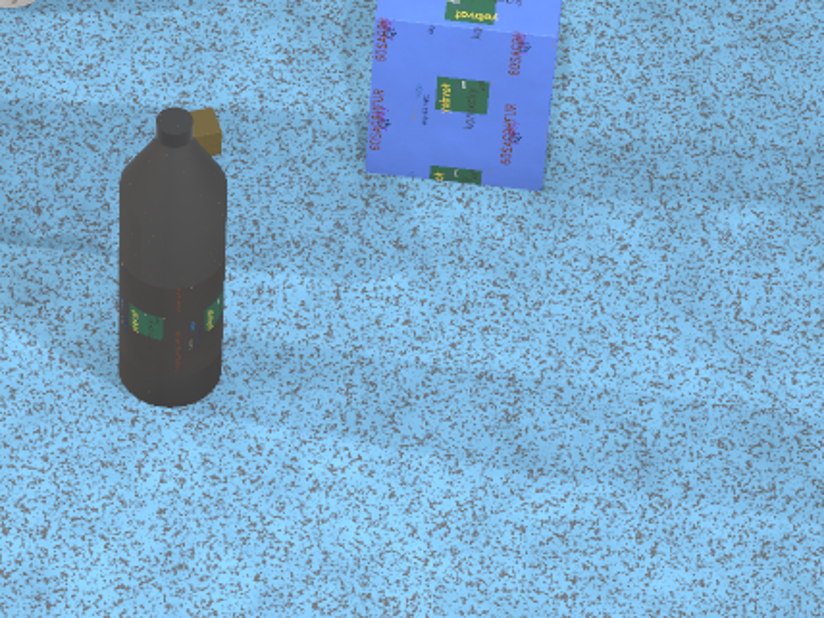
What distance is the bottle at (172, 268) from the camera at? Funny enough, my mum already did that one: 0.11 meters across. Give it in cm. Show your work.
Physical size ~ 11.0 cm (from the question)
Opposite edges: (120, 257), (224, 258)
Size in pixels = sqrt((224 - 120)**2 + (258 - 257)**2) = 104 px
Focal length ~ 4860 px
Depth = focal length * physical size / size in pixels = 4860 * 11.0 / 104 = 514.0 cm
